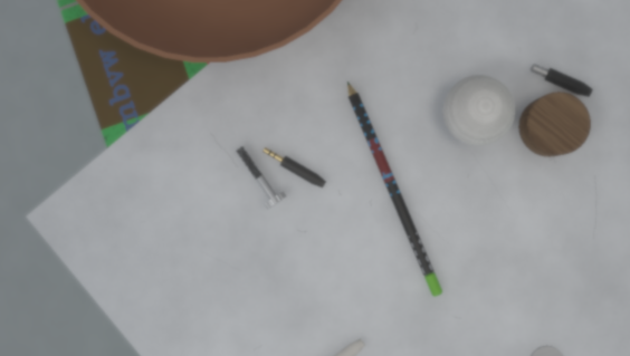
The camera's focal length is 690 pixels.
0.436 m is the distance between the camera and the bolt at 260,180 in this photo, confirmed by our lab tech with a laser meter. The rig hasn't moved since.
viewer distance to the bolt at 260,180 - 0.436 m
